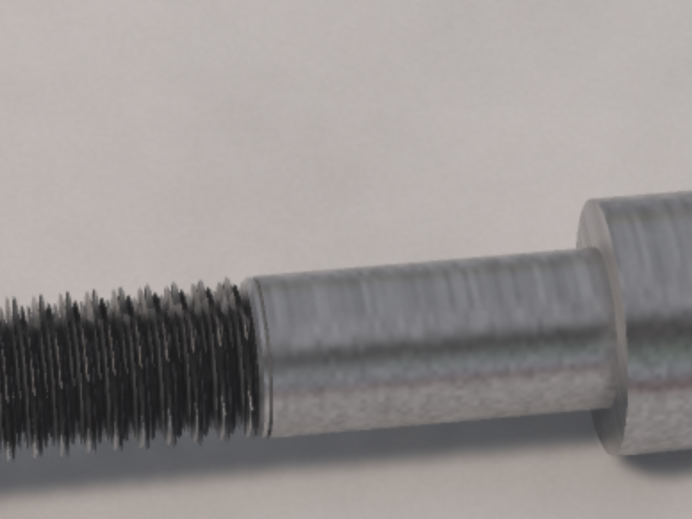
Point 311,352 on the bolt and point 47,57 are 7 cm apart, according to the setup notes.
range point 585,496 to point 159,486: 4 cm
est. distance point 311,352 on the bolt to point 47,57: 7 cm
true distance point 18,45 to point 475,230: 6 cm
